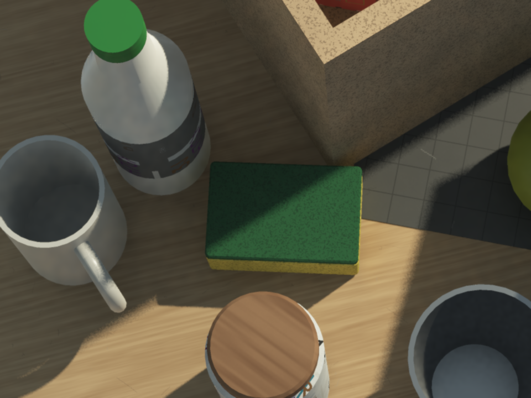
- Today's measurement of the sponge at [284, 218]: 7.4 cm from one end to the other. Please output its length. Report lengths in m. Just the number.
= 0.074
